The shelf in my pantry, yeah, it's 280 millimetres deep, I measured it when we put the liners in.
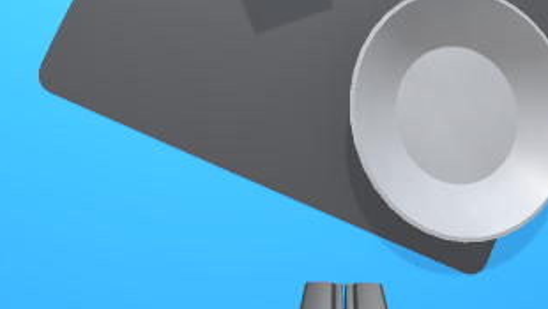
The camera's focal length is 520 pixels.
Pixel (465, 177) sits 337 millimetres from the camera.
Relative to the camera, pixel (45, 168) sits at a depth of 306 millimetres.
